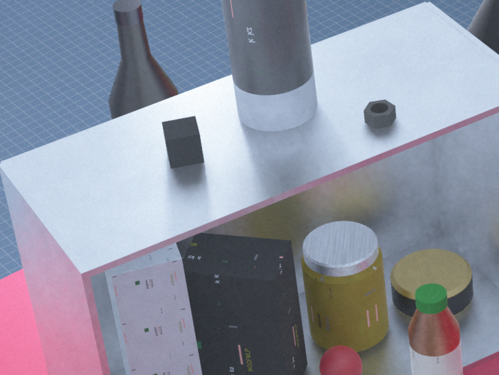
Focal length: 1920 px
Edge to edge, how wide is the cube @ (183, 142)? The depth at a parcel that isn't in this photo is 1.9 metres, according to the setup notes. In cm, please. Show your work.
Distance ≈ 173.9 cm
Opposite edges: (166, 145), (200, 138)
Span in the image = √((200 − 166)² + (145 − 138)²) = 35 px
Actual span = distance × span in the image / focal length = 173.9 × 35 / 1920 = 3.2 cm
